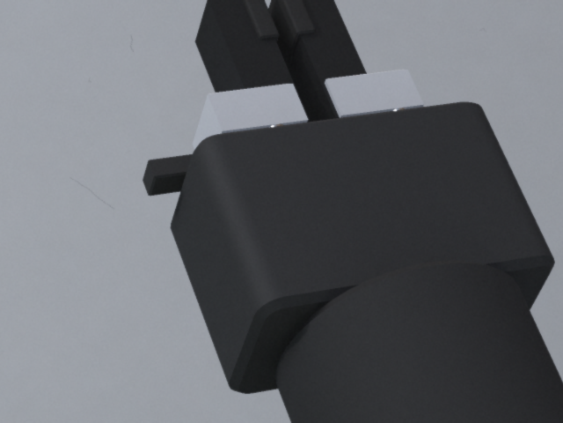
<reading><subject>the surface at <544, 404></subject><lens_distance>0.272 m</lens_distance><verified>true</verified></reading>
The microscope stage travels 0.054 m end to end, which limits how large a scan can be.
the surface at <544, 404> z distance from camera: 0.272 m
